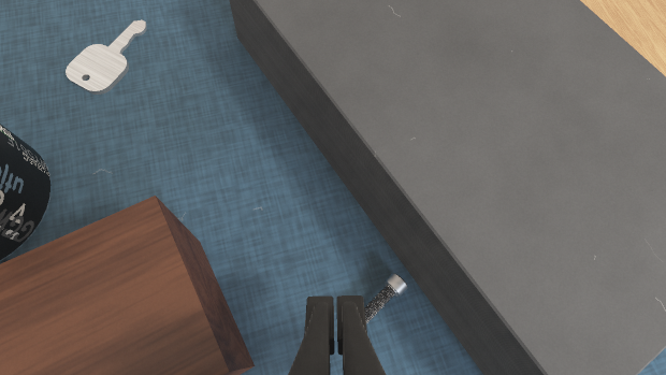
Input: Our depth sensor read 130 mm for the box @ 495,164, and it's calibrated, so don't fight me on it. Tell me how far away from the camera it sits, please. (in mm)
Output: 130 mm.
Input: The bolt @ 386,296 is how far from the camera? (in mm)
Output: 151 mm.
